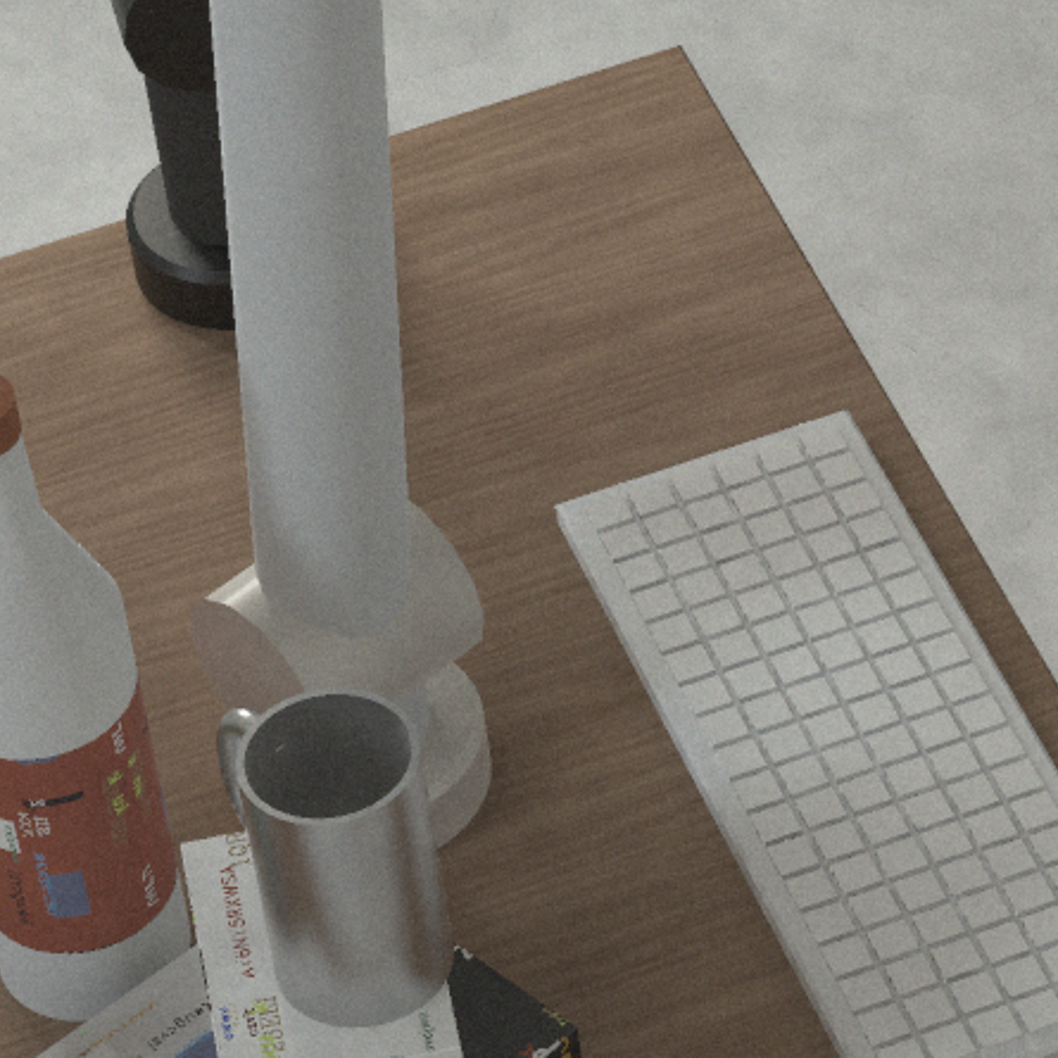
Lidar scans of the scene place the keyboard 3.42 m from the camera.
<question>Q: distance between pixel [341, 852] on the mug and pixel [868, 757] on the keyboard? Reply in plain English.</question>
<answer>The straight-line distance between pixel [341, 852] on the mug and pixel [868, 757] on the keyboard is 0.46 m.</answer>
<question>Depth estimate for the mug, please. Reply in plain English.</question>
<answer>The depth of the mug is 3.02 m.</answer>
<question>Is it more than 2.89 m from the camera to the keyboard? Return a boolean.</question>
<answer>True</answer>
